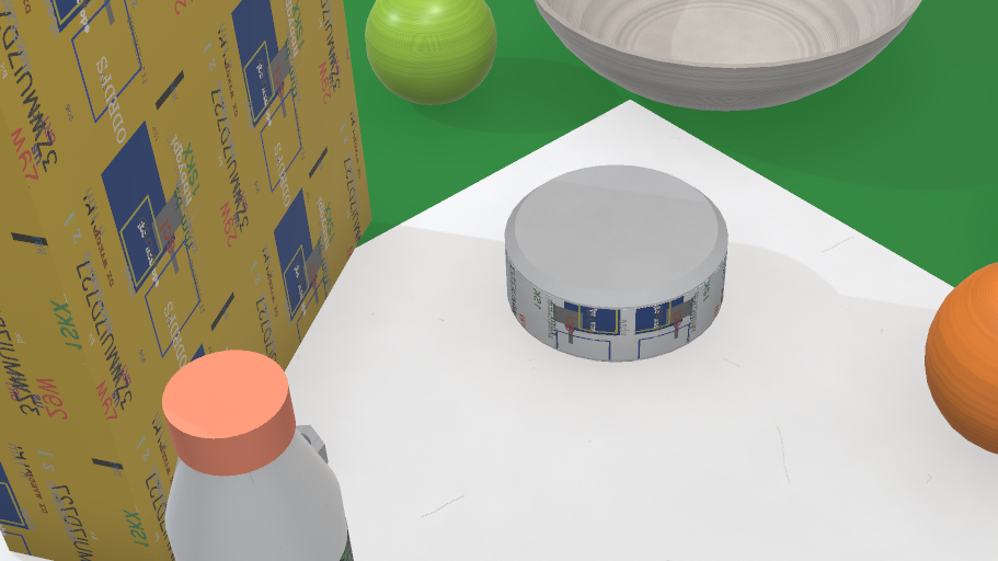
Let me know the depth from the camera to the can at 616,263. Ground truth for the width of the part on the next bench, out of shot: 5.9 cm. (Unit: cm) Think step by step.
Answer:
Real size ≈ 8.1 cm
Edge pixels: (507, 268), (725, 257)
Size in the image = sqrt((725 - 507)^2 + (268 - 257)^2) = 218 px
Focal length ≈ 1450 px
Distance from the camera = focal length * real size / size in the image = 1450 * 8.1 / 218 = 53.9 cm
